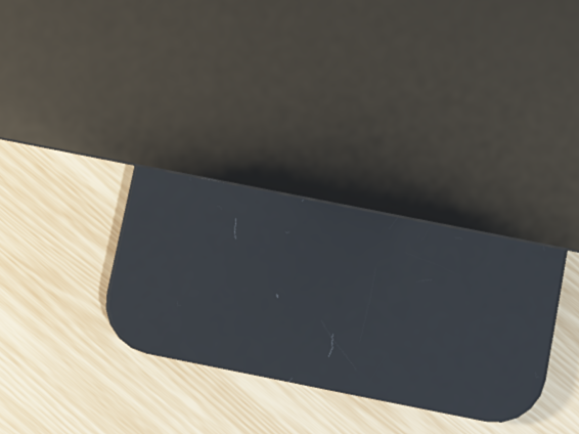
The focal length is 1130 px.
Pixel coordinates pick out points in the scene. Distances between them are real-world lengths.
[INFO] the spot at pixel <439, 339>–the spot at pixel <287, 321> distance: 7 cm
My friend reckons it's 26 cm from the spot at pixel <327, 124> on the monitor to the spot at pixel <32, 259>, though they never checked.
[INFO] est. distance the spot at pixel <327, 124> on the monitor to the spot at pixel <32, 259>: 28 cm
